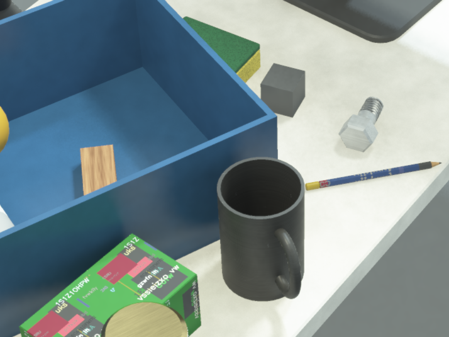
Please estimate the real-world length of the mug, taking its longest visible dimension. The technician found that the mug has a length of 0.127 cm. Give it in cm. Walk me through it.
0.127 cm can't be right, so I'll go by the picture.
Distance ≈ 116.6 cm
Endpoints: (260, 157), (260, 301)
Span in the image = 301 − 157 = 144 px
Focal length ≈ 1340 px
True span = distance × span in the image ÷ focal length = 116.6 × 144 ÷ 1340 = 12.5 cm
